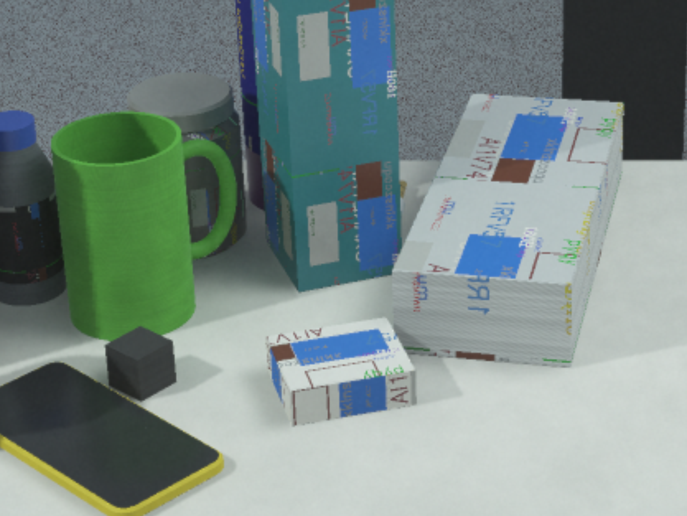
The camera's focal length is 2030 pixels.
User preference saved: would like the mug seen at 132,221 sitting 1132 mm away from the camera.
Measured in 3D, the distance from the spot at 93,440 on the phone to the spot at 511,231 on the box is 272 mm.
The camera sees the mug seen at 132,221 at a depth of 1151 mm.
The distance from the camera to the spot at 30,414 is 1106 mm.
